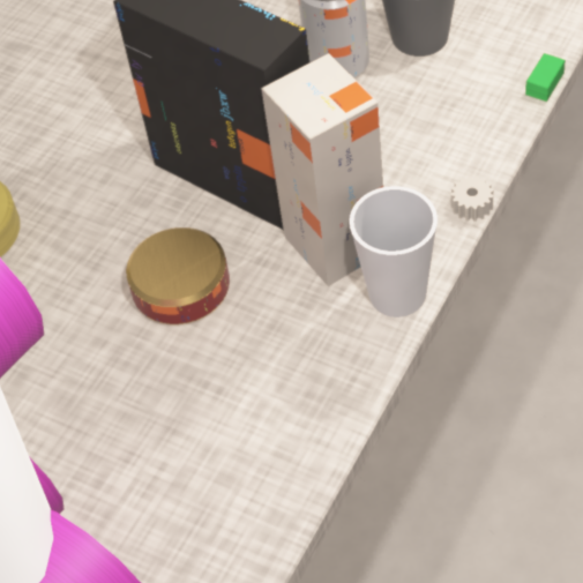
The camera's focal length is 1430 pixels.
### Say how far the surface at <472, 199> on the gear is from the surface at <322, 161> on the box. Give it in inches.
roughly 8 inches

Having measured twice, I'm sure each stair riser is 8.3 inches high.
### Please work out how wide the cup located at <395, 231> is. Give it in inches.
My estimate is 2.4 inches.

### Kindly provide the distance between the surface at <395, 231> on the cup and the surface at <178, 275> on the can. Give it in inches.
They're about 7.4 inches apart.

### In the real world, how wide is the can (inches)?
Approximately 3.3 inches.

